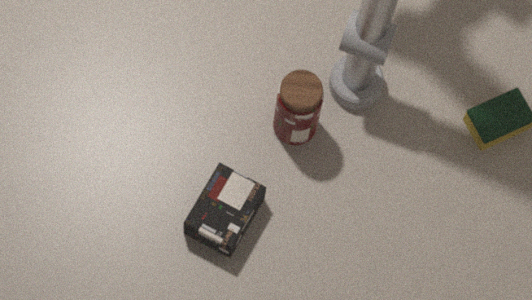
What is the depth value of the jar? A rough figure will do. 2.2 metres
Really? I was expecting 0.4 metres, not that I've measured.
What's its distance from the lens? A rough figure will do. 2.2 metres
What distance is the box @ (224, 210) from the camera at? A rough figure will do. 2.2 metres
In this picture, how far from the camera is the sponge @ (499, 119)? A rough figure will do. 2.3 metres
